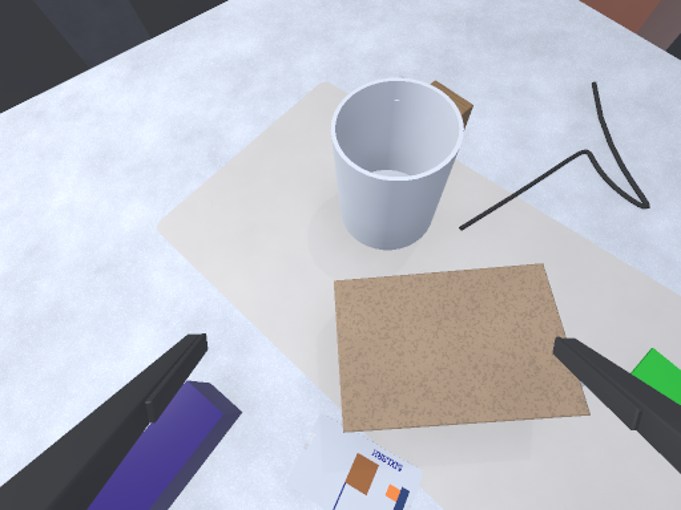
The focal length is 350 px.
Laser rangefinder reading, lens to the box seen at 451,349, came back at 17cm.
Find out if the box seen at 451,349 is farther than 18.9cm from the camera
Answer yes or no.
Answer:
No.
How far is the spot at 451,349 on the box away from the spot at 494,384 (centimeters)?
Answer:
2.4
